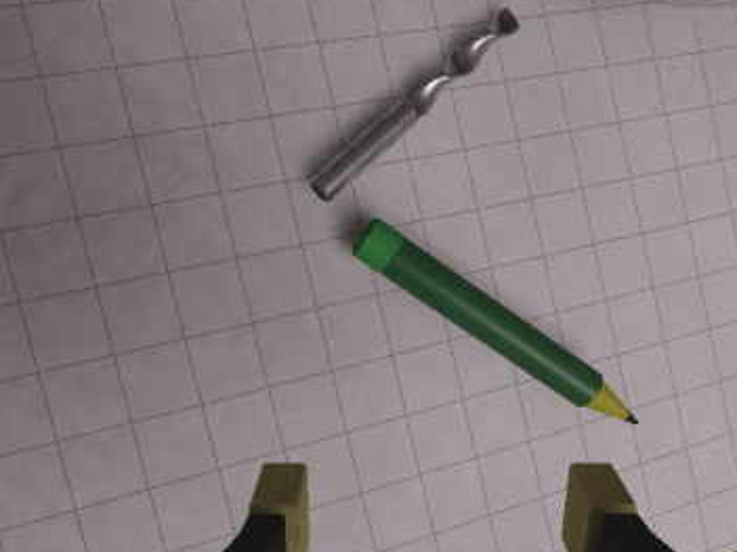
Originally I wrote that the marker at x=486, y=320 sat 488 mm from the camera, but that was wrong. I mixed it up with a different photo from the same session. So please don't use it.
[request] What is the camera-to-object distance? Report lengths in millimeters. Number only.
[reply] 209
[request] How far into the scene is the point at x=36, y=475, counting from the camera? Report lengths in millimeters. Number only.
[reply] 189
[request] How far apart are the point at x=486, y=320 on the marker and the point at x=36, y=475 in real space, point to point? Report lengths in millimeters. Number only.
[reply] 138
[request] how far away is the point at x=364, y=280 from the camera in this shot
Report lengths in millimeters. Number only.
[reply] 215
